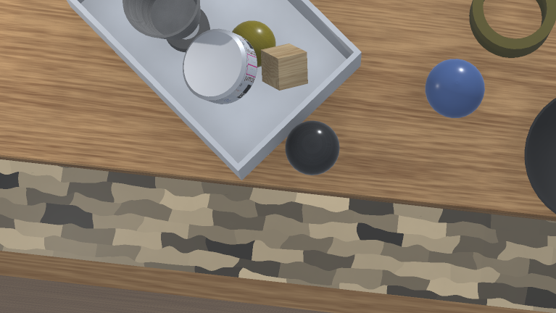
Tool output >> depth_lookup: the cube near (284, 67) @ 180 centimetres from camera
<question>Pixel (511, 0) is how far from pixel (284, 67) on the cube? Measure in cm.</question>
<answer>Straight line: 28 cm.</answer>
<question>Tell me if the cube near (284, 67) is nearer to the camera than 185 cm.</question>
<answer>Yes.</answer>
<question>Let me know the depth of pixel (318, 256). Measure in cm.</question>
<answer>That's 270 cm.</answer>
